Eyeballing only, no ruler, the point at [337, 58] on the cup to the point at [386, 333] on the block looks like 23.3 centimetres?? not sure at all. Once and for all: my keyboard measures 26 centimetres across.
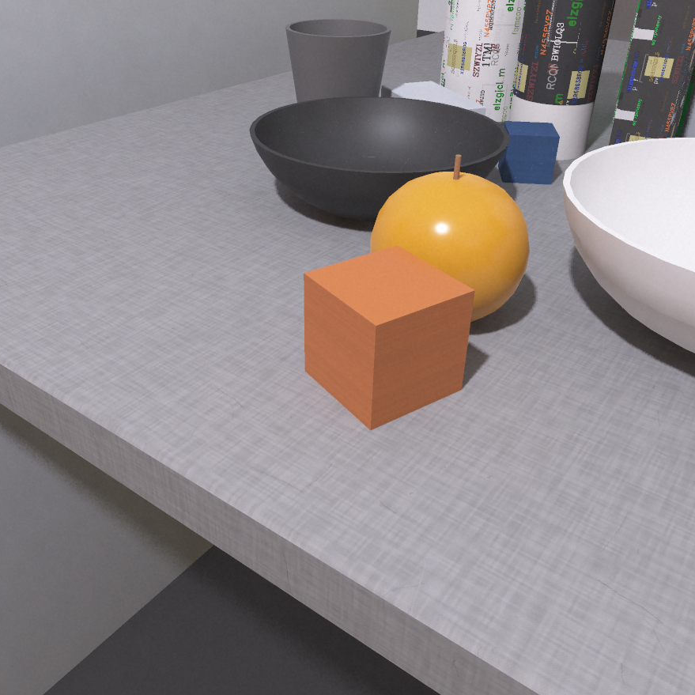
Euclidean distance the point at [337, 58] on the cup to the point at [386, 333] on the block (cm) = 32.4
